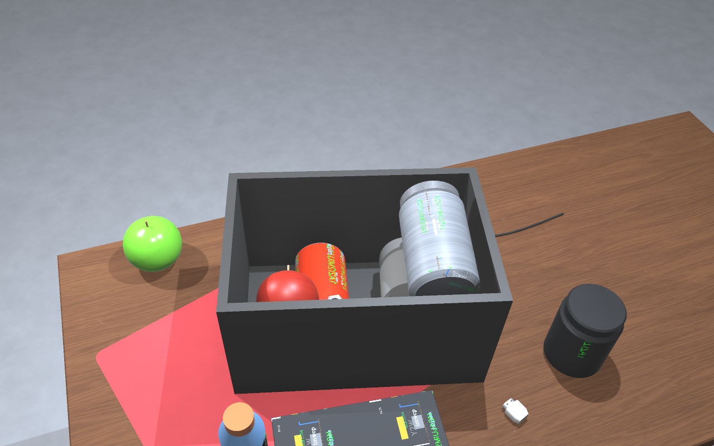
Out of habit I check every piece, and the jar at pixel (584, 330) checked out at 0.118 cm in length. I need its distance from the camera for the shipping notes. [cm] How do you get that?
0.118 cm can't be right, so I'll go by the picture.
Real size ~ 11.8 cm
Opposite edges: (563, 374), (606, 288)
Size in the image = sqrt((606 - 563)**2 + (374 - 288)**2) = 96 px
Focal length ~ 650 px
Distance = focal length * real size / size in the image = 650 * 11.8 / 96 = 79.9 cm
